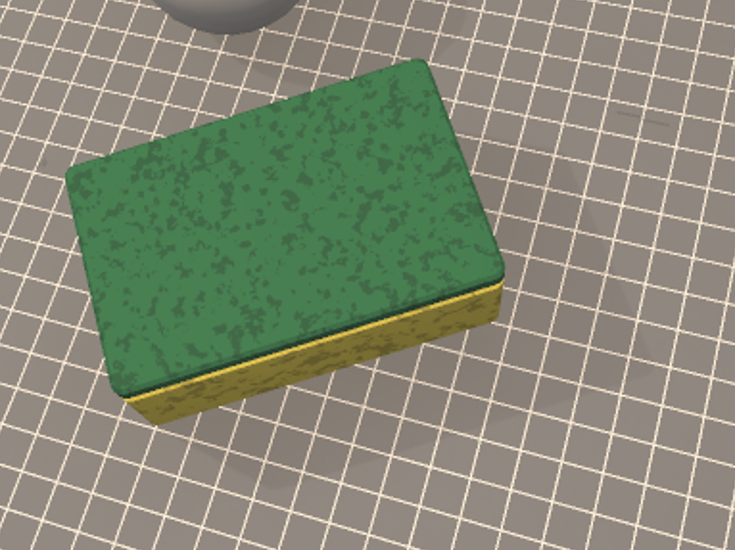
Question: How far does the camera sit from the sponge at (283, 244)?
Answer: 0.264 m

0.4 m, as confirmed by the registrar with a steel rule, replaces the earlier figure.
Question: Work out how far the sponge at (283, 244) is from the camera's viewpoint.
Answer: 0.4 m

